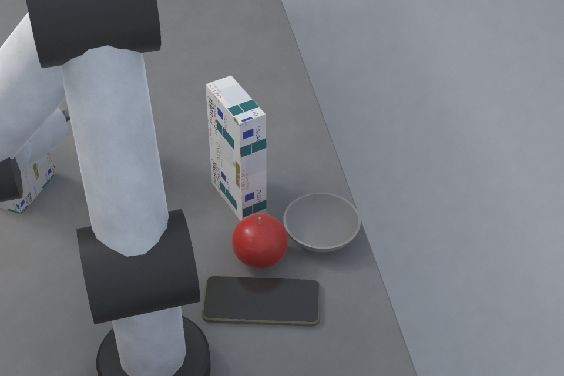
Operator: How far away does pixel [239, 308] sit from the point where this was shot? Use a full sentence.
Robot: The camera is separated from pixel [239, 308] by 1.06 meters.
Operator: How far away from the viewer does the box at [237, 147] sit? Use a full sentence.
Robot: The camera sees the box at [237, 147] at a depth of 1.08 meters.
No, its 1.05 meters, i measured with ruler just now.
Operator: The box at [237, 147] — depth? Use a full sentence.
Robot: The range from the camera to the box at [237, 147] is 1.05 meters.
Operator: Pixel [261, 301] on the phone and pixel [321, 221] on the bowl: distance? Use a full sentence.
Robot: The segment joining pixel [261, 301] on the phone and pixel [321, 221] on the bowl has a length of 0.16 meters.
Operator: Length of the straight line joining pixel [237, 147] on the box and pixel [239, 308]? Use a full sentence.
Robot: As the crow flies, pixel [237, 147] on the box to pixel [239, 308] is 0.19 meters.
